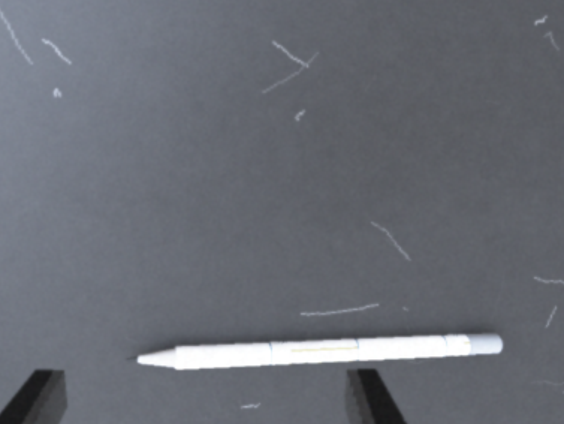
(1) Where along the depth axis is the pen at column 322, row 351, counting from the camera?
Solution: ~0.212 m
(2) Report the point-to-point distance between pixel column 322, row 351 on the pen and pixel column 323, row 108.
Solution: ~0.088 m
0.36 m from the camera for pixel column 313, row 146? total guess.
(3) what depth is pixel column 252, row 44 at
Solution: ~0.168 m
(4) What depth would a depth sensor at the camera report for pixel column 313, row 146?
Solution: ~0.186 m
